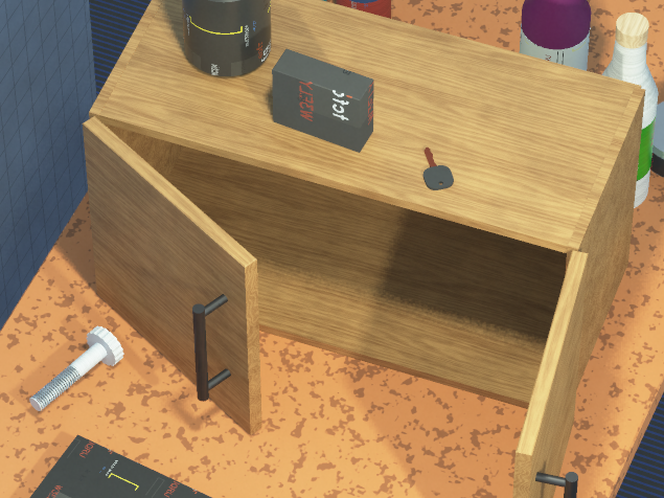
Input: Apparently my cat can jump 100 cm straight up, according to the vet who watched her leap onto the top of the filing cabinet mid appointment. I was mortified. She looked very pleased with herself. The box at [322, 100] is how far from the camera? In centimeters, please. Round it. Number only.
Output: 300
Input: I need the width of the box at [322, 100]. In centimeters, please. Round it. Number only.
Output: 9
